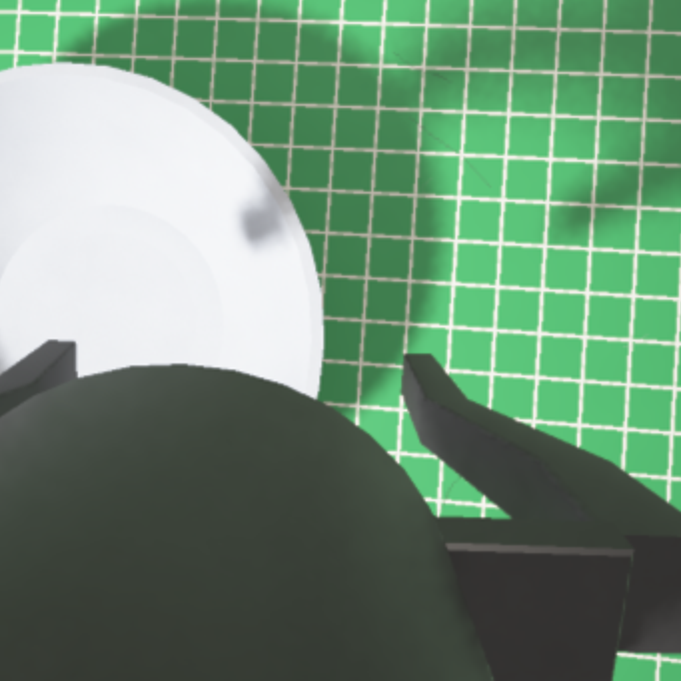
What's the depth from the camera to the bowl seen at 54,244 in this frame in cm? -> 19.9 centimetres
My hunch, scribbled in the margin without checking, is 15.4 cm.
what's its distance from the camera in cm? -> 19.9 centimetres
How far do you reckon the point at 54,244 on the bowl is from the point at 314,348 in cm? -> 9.2 centimetres
